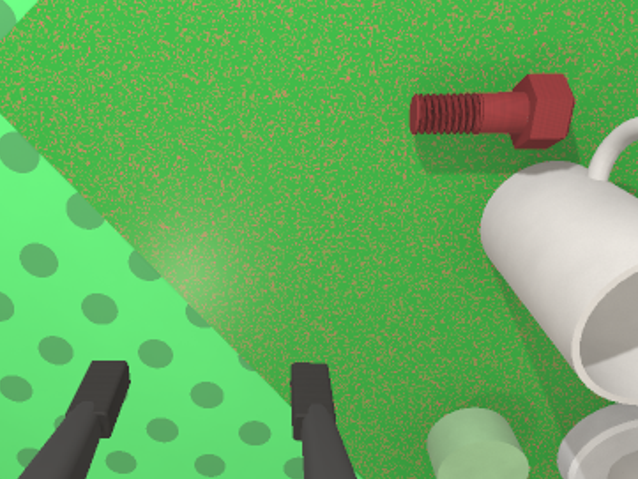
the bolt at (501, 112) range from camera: 10.7 inches.
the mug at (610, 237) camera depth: 8.9 inches.
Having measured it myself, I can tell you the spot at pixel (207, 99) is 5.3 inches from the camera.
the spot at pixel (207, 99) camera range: 5.3 inches.
